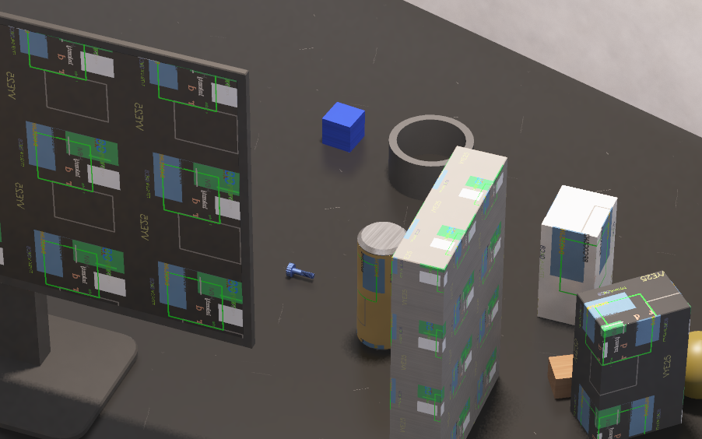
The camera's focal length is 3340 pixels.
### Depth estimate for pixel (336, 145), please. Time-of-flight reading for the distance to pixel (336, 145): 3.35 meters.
3.35 meters

